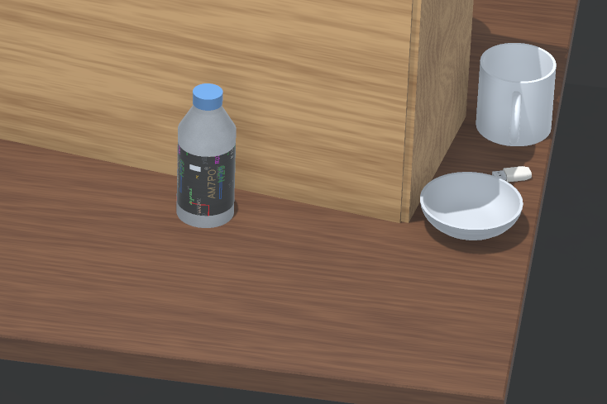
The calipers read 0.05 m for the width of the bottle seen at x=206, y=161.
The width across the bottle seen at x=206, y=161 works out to 0.05 m.
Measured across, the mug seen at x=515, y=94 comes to 0.07 m.
